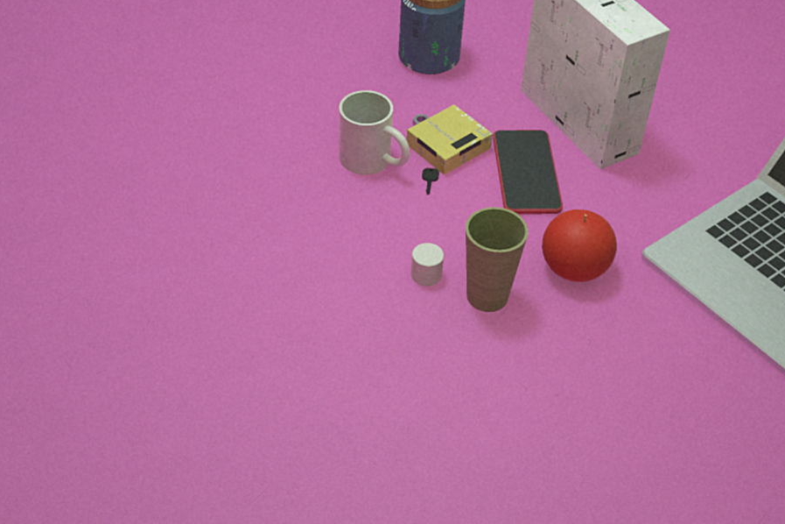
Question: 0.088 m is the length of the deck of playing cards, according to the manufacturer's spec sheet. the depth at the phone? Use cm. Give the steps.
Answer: Actual size ≈ 7.1 cm
Endpoints: (499, 176), (555, 167)
Size in the image = √((555 − 499)² + (176 − 167)²) = 57 px
Focal length ≈ 1200 px
Depth = focal length × actual size / size in the image = 1200 × 7.1 / 57 = 149.5 cm
